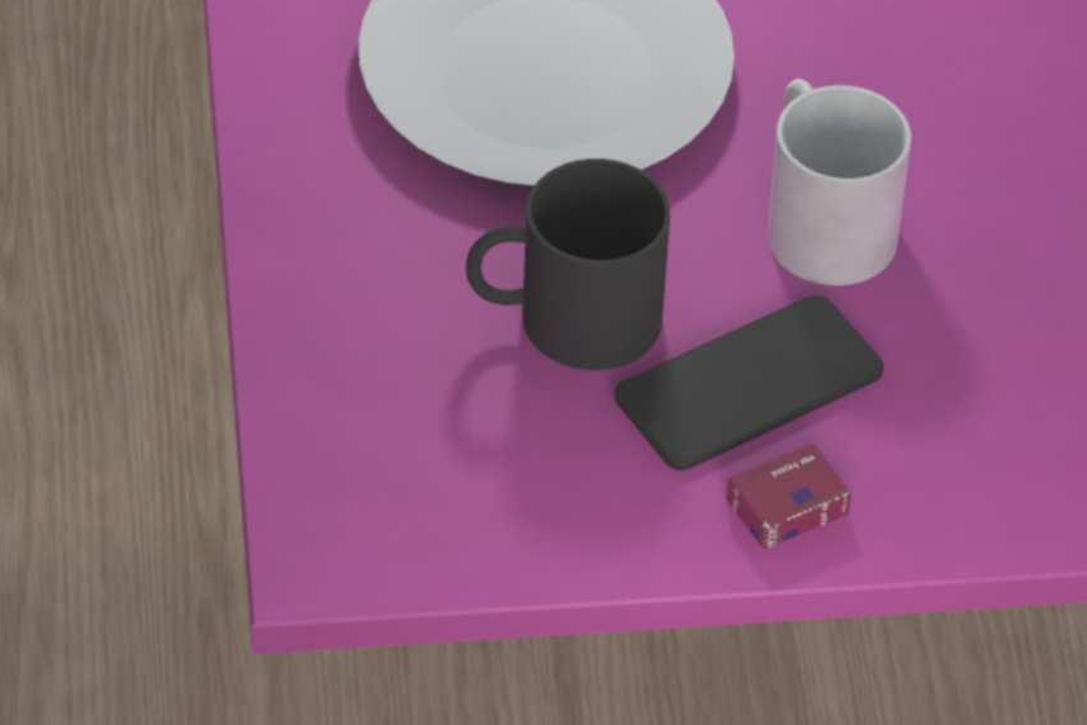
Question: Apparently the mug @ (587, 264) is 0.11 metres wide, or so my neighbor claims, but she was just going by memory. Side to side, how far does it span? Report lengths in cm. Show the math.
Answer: Distance ≈ 282.7 cm
Edges: (526, 331), (664, 192)
Size in pixels = √((664 − 526)² + (331 − 192)²) = 196 px
Focal length ≈ 4570 px
Physical size = distance × size in pixels ÷ focal length = 282.7 × 196 ÷ 4570 = 12.1 cm
